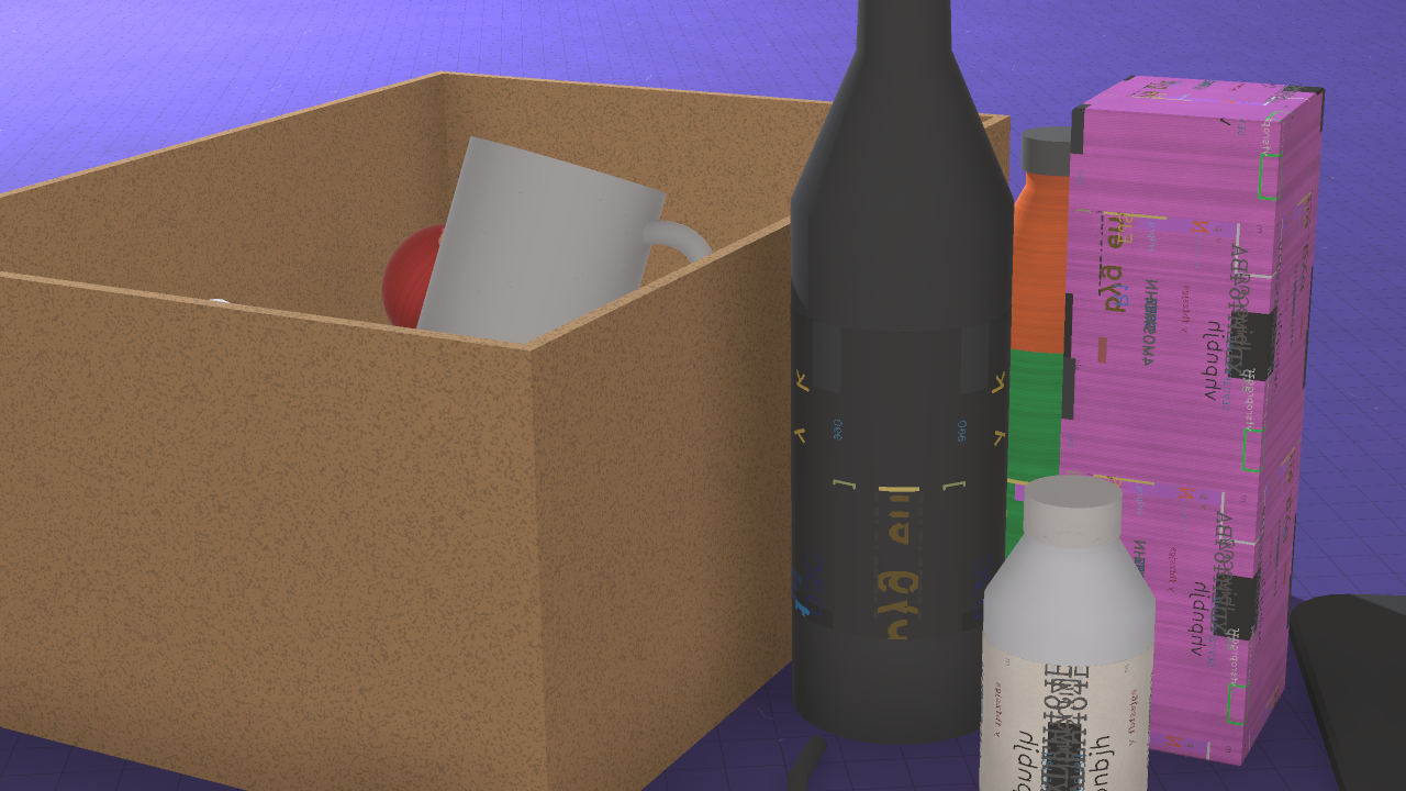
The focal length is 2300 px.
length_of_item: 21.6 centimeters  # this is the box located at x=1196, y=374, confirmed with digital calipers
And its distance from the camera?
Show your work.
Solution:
Real size = 21.6 cm (as stated)
Edges: (1155, 750), (1200, 79)
Apparent size = √((1200 - 1155)² + (750 - 79)²) = 673 px
Depth = focal length · real size / apparent size = 2300 · 21.6 / 673 = 73.8 cm
